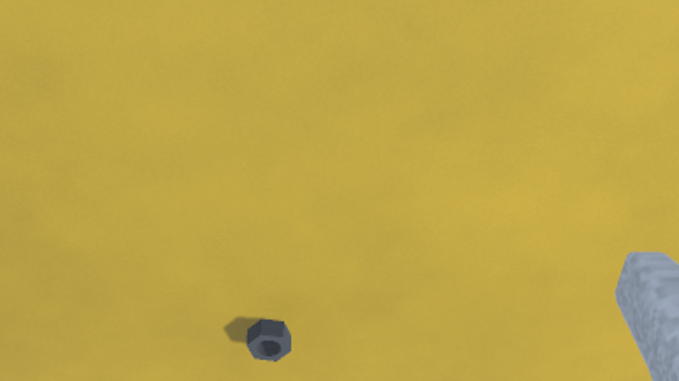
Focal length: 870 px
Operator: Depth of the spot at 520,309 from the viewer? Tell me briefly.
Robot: Its depth is about 0.286 meters.
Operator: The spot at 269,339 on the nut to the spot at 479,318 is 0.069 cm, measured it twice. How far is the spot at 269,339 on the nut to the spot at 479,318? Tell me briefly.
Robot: About 0.069 meters, going by the photo. Is 0.069 cm a typo?
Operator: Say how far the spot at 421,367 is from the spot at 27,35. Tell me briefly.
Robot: Somewhere around 0.173 meters.
